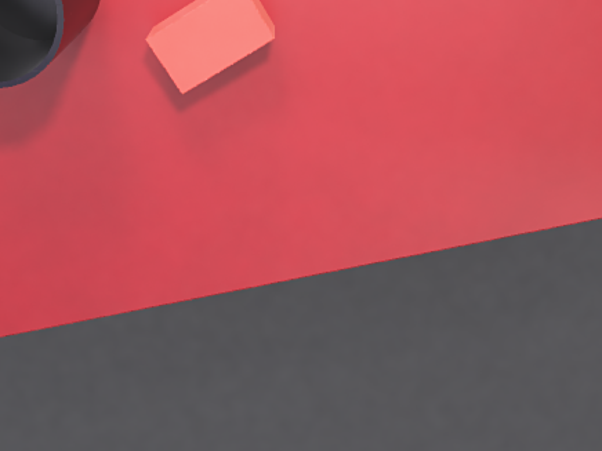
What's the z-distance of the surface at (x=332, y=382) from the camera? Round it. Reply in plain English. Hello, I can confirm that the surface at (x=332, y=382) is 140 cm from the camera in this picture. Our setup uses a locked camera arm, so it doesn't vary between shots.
140 cm from the camera.

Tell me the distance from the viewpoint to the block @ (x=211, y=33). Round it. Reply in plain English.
42 cm.

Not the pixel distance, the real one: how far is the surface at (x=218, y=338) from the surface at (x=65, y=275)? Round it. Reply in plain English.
I get 84 cm.

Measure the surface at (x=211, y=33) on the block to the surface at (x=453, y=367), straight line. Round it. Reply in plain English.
It comes to 110 cm.

